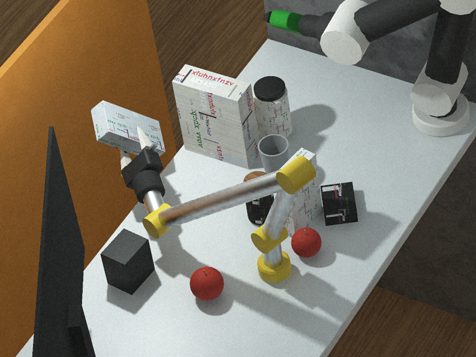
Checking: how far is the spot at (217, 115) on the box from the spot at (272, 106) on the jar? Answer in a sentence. A string stretched from the spot at (217, 115) on the box to the spot at (272, 106) on the jar would measure 13 cm.
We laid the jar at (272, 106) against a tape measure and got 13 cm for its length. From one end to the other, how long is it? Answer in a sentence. The span of the jar at (272, 106) along its longest direction is 13 cm.
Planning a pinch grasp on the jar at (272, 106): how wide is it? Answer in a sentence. The jar at (272, 106) has a width of 7 cm.
